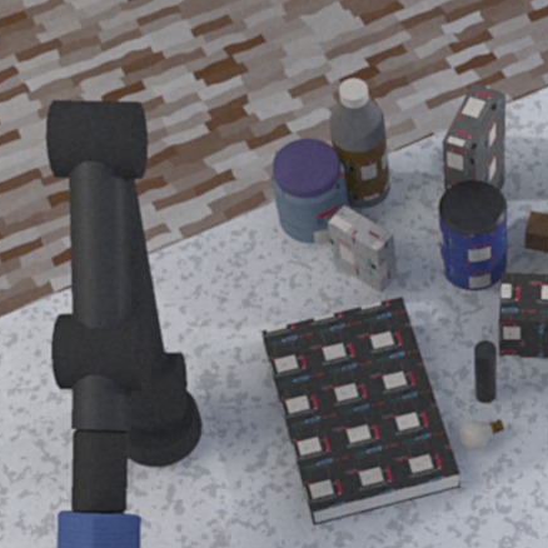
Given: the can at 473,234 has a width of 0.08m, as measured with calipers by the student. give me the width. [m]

That's given as 0.08m.

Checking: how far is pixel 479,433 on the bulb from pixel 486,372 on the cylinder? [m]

It comes to 0.07m.

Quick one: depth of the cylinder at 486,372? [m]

It's 2.01m away.

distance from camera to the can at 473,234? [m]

It's 2.05m away.

